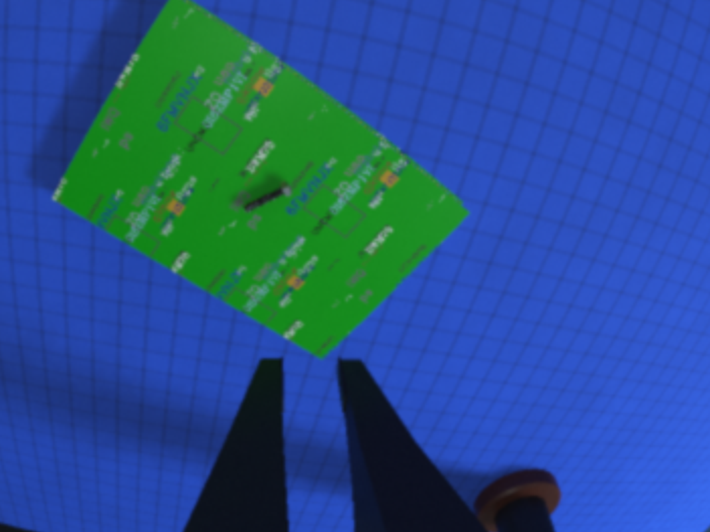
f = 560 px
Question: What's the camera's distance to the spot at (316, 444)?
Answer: 44.7 centimeters

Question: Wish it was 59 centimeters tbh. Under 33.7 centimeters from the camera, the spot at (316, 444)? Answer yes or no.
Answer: No

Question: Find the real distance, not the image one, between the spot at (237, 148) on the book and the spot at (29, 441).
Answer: 34.1 centimeters

